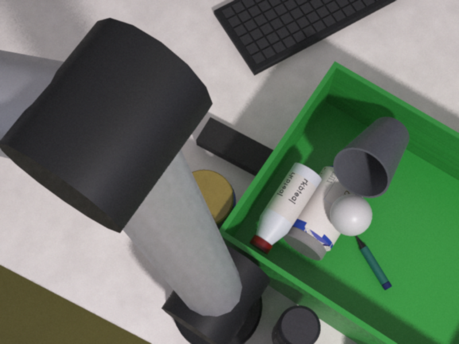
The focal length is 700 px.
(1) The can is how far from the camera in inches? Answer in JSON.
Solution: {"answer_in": 33.8}
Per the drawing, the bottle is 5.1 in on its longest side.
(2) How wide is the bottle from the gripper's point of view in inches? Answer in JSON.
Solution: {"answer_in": 1.7}
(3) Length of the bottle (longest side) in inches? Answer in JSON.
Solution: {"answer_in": 5.1}
